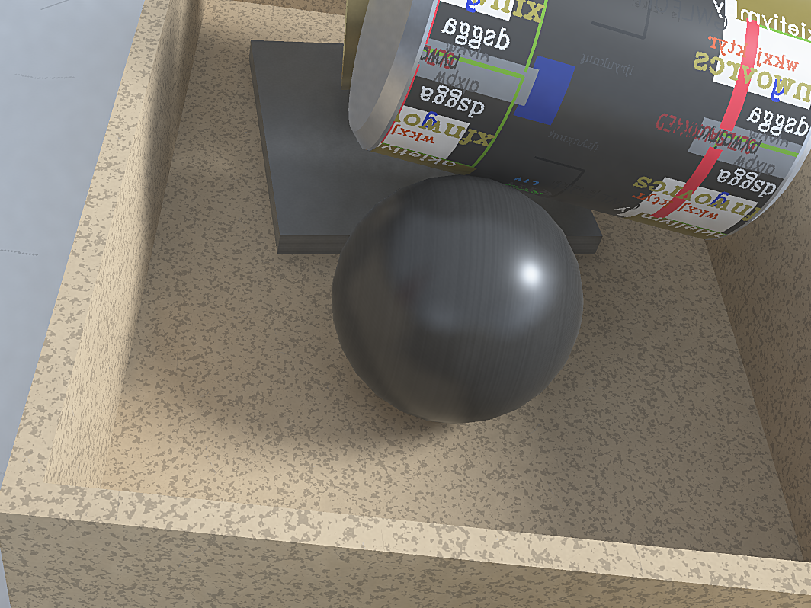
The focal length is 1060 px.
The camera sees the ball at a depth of 25.2 cm.
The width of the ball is 6.4 cm.
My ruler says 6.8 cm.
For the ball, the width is 6.8 cm.
